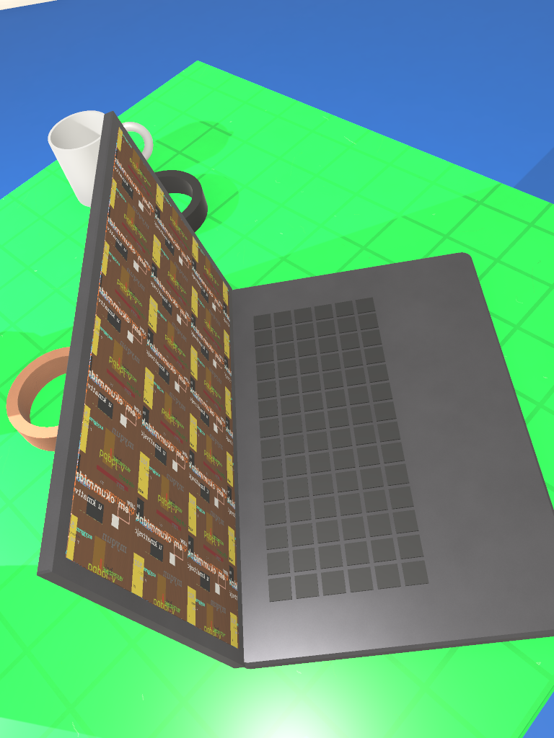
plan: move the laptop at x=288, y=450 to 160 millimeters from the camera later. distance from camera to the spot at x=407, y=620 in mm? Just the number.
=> 455
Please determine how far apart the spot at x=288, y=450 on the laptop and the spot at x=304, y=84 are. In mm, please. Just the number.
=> 1749
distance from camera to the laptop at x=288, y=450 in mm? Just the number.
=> 544
